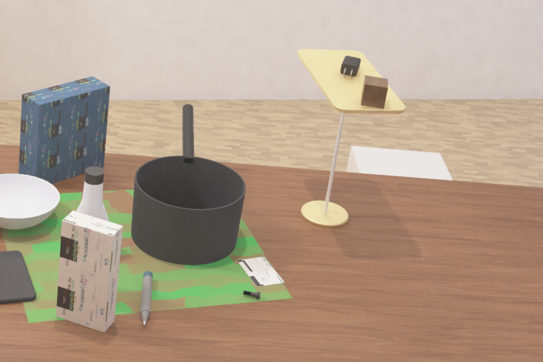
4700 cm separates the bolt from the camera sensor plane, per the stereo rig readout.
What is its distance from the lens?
Roughly 199 cm. The 4700 cm figure must have the wrong number or unit.
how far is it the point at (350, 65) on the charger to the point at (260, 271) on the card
Just about 41 cm.
